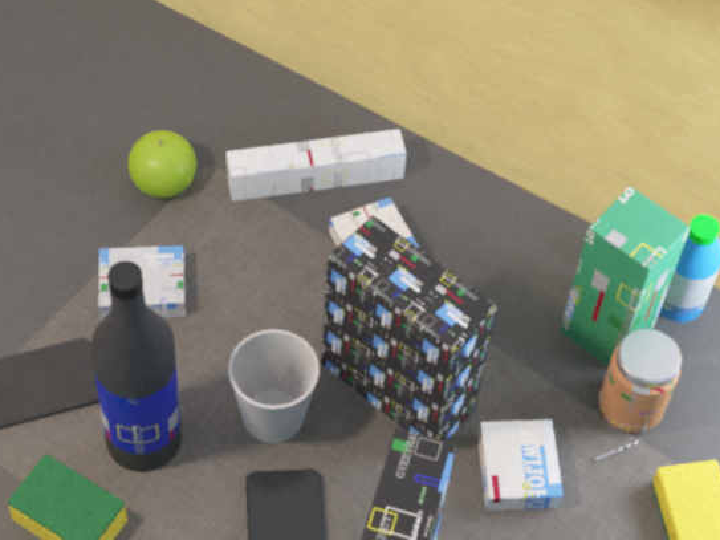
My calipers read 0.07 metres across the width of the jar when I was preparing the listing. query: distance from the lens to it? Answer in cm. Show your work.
Real size ≈ 7.0 cm (as stated)
Opposite edges: (607, 369), (673, 391)
Size in pixels = sqrt((673 - 607)^2 + (391 - 369)^2) = 70 px
Focal length ≈ 1720 px
Distance = focal length * real size / size in pixels = 1720 * 7.0 / 70 = 172.0 cm
